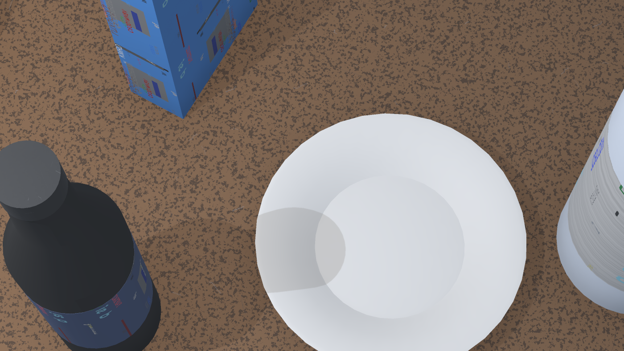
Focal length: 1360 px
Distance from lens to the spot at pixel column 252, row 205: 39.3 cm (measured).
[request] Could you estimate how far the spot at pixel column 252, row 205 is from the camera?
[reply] 39.3 cm
